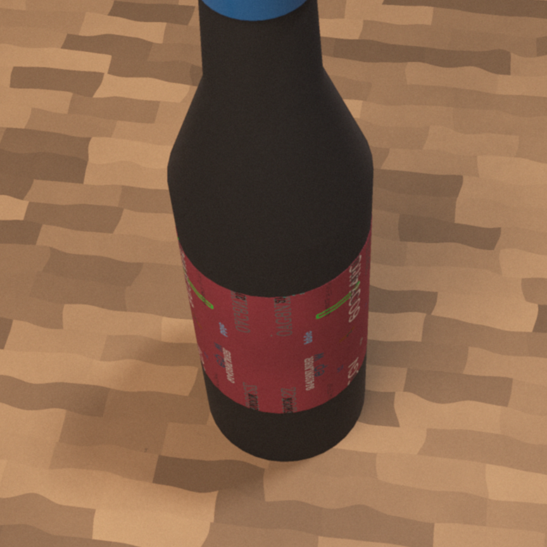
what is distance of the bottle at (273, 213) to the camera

Estimated at 13.6 inches.

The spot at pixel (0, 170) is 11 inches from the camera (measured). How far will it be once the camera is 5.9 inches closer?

That comes to 5.1 inches.

